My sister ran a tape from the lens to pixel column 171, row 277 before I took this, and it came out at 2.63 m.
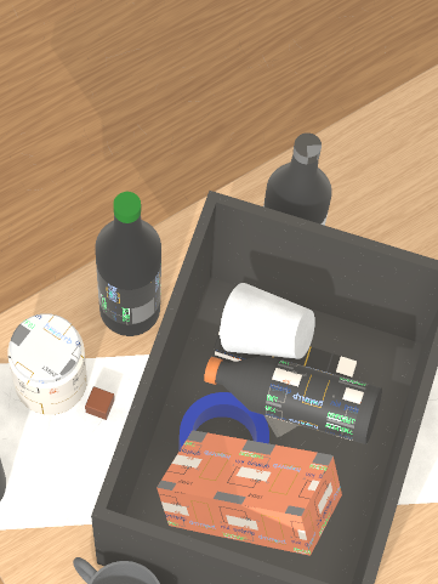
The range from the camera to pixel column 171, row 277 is 2.63 m.
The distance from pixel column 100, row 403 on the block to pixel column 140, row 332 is 0.14 m.
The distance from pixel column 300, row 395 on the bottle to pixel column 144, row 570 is 0.33 m.
